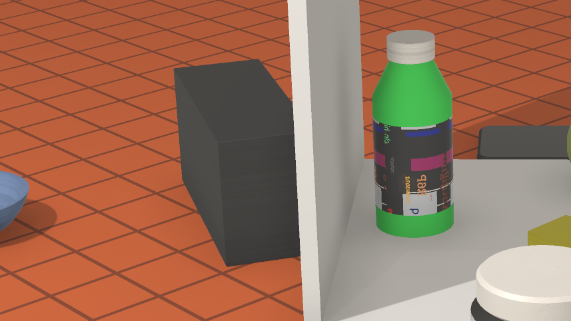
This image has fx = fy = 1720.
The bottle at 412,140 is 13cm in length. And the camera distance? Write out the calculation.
Real size = 13.0 cm, as given
Edge pixels: (410, 30), (414, 237)
Size in pixels = sqrt((414 - 410)^2 + (237 - 30)^2) = 207 px
Depth = focal length * real size / size in pixels = 1720 * 13.0 / 207 = 108.0 cm
